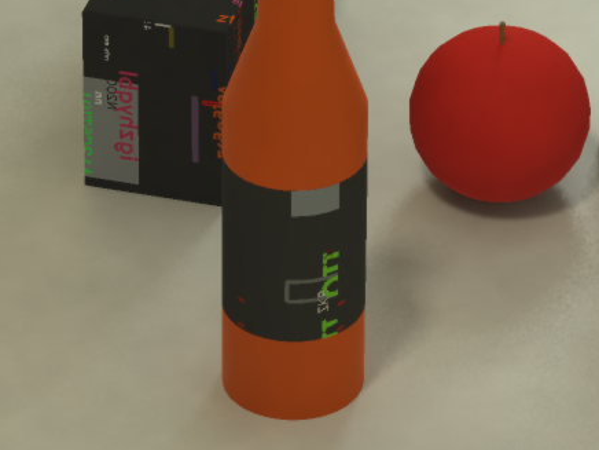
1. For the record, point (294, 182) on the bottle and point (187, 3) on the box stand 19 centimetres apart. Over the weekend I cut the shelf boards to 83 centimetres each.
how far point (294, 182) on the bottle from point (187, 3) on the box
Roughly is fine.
19 centimetres
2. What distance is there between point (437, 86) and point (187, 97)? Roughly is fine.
11 centimetres
